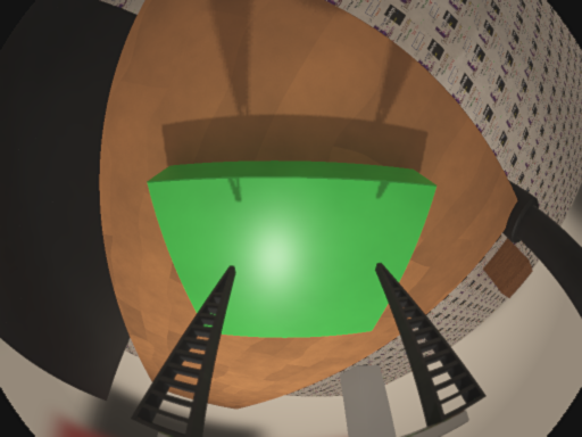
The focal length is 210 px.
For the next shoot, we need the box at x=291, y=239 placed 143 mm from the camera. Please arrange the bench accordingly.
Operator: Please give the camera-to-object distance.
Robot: ~156 mm
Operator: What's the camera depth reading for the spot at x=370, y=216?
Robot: ~148 mm
